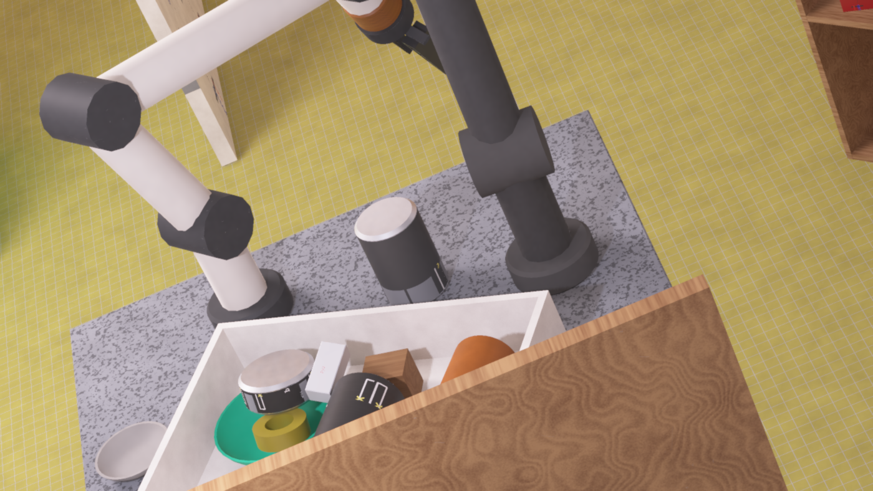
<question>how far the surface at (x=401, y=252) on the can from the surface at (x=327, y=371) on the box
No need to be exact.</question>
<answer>0.2 meters</answer>
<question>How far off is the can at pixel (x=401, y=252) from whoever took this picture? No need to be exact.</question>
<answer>2.7 meters</answer>
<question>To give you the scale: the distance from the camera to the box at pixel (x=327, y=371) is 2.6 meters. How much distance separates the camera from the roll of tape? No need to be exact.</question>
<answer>2.6 meters</answer>
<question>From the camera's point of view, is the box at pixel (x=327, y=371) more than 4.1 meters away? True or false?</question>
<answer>false</answer>
